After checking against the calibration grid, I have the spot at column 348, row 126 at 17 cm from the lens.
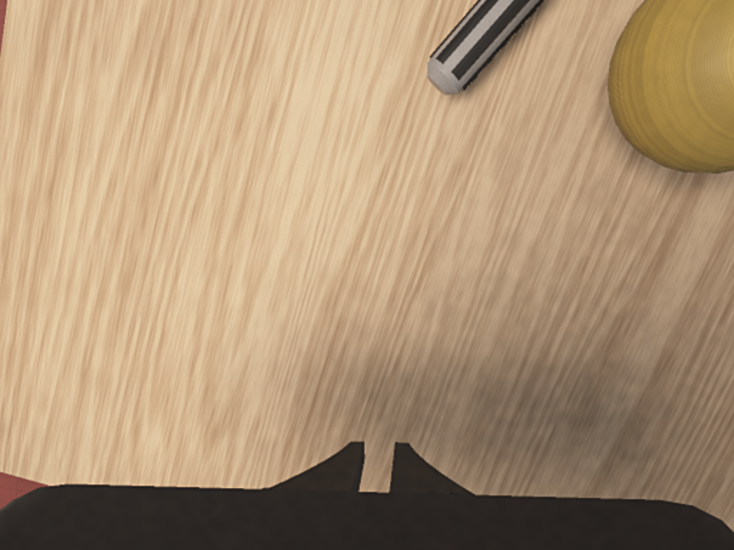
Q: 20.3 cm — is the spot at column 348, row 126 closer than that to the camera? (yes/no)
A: yes
